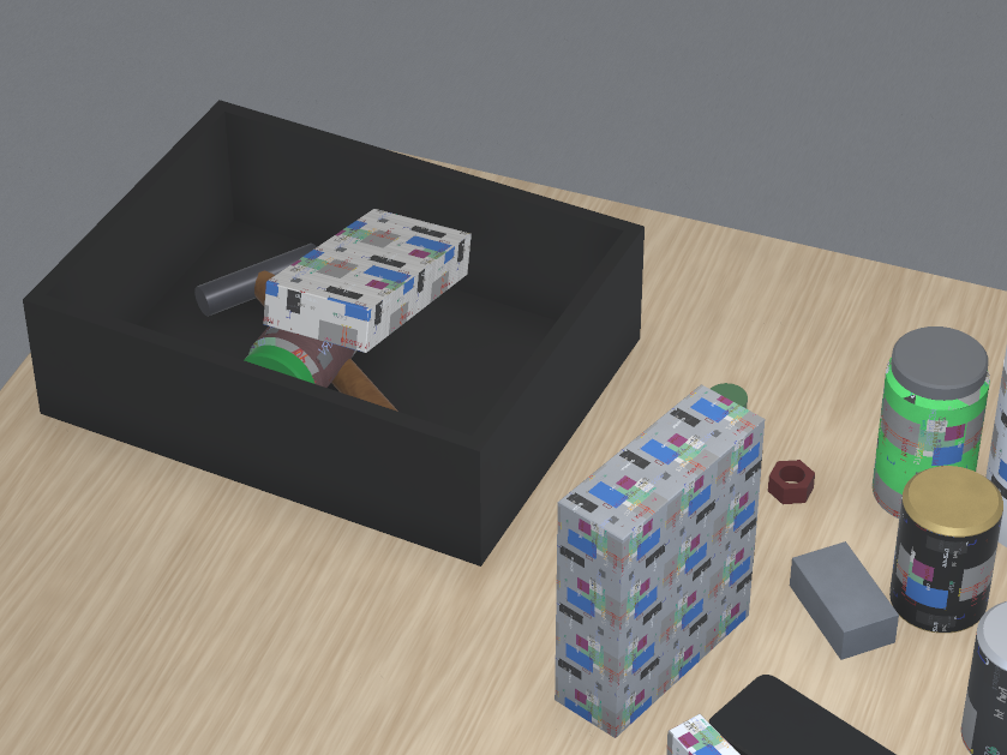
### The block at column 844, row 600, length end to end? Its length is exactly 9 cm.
9 cm.

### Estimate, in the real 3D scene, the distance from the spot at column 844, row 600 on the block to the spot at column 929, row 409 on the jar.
16 cm.

